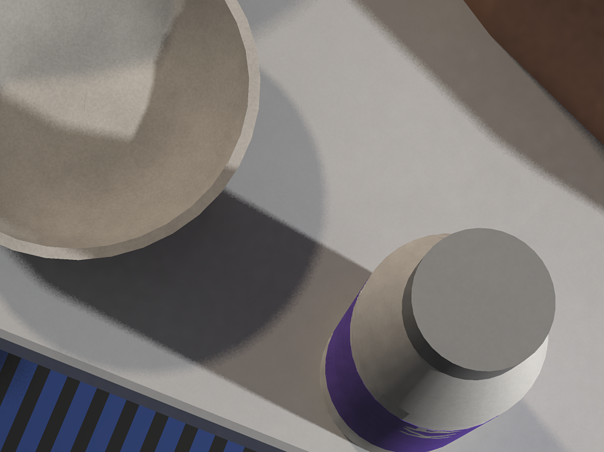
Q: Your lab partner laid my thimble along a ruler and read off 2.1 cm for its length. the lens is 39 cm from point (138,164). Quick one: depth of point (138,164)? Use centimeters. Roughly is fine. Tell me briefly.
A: Point (138,164) has a depth from the camera of 39 cm.
